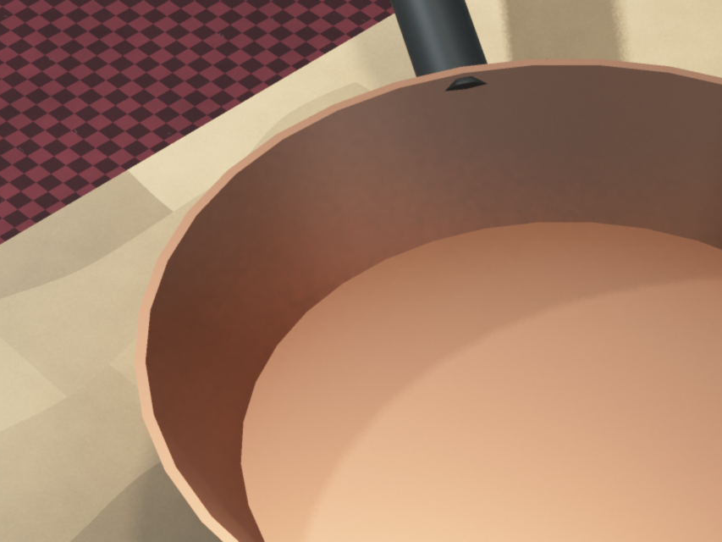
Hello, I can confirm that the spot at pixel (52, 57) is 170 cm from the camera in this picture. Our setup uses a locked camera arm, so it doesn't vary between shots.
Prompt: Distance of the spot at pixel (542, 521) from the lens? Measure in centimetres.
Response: About 69.8 cm

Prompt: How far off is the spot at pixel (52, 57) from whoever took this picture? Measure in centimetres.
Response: 170 cm

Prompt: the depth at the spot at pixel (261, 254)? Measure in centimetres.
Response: About 73.9 cm

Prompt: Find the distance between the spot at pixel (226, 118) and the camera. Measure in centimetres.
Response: About 80.6 cm

